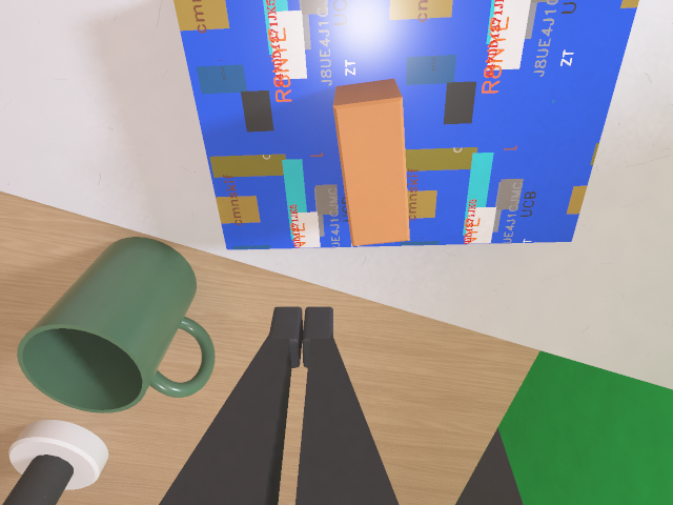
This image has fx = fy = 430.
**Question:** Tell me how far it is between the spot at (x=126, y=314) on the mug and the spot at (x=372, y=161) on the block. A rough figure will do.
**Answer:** 0.17 m

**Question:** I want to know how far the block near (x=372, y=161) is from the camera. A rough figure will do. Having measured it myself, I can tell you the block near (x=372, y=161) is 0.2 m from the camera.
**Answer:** 0.2 m

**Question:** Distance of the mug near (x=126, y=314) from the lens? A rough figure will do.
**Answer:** 0.26 m

